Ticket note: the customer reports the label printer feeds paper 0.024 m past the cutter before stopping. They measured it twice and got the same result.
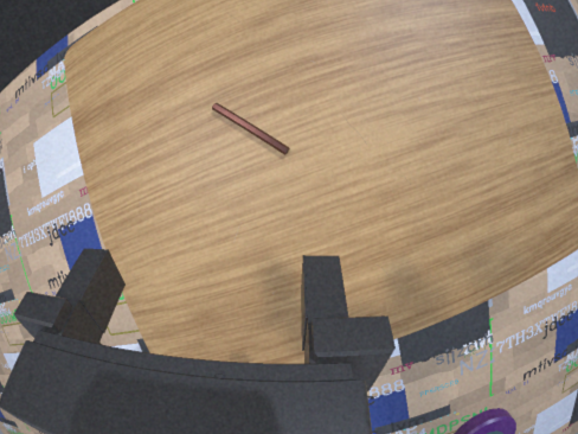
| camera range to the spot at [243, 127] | 0.245 m |
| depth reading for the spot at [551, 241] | 0.232 m |
